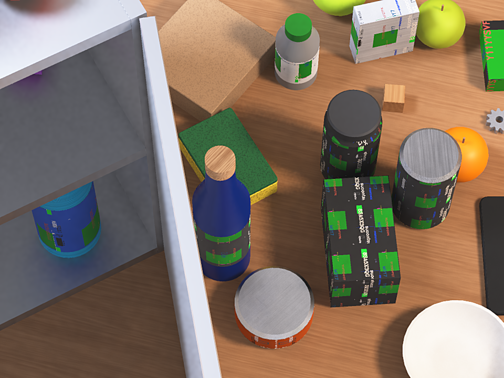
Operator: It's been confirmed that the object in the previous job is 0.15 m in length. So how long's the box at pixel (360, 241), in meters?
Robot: 0.14 m
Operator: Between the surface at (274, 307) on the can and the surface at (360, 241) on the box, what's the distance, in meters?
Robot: 0.11 m
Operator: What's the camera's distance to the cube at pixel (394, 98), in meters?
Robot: 1.87 m
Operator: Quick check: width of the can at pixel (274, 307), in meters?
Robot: 0.08 m
